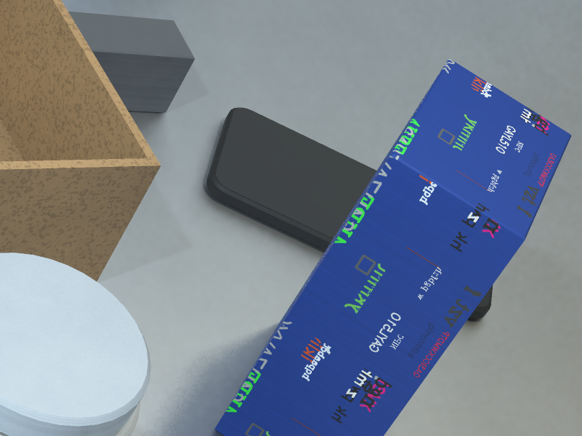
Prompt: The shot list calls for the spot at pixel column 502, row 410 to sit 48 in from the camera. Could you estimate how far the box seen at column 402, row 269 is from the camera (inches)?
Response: 31.3 in

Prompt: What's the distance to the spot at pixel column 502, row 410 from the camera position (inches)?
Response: 38.1 in

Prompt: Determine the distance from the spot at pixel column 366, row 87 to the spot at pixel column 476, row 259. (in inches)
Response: 14 in

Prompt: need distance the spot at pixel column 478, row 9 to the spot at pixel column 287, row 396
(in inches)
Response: 18.5 in

